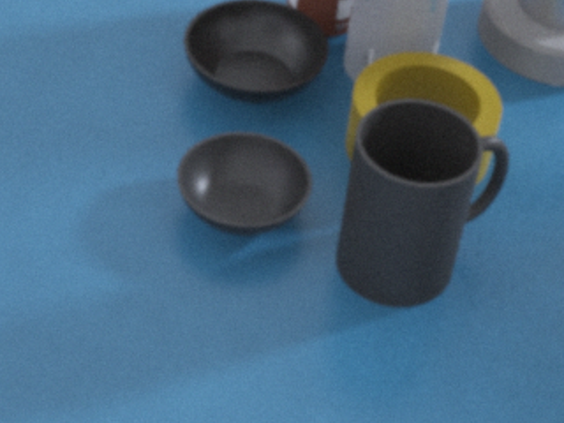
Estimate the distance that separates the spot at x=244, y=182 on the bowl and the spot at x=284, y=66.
133 millimetres
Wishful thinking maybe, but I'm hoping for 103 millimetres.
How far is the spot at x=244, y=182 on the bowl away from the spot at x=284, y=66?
133 millimetres
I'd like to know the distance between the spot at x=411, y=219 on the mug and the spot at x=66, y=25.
372 millimetres
